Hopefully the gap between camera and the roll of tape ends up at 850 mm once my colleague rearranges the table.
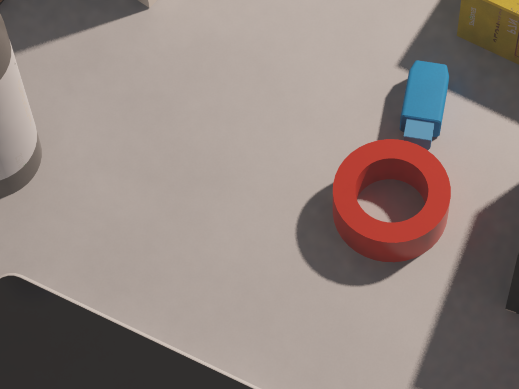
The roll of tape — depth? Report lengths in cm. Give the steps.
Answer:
Actual size ≈ 5.1 cm
Opposite edges: (332, 200), (449, 200)
Size in pixels = 449 − 332 = 117 px
Focal length ≈ 1630 px
Depth = focal length × actual size ÷ size in pixels = 1630 × 5.1 ÷ 117 = 71.1 cm
